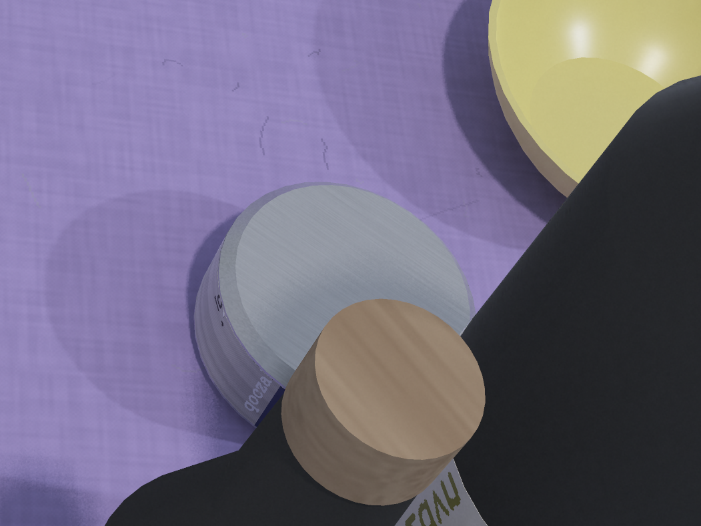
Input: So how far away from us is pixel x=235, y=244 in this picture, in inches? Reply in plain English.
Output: The distance between the lens and pixel x=235, y=244 is 21.5 inches.
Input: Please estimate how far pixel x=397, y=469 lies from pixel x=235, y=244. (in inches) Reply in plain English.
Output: Straight-line distance, pixel x=397, y=469 to pixel x=235, y=244: 10.4 inches.
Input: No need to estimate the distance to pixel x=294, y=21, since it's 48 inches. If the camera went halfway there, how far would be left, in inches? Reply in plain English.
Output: That would be 24 inches.
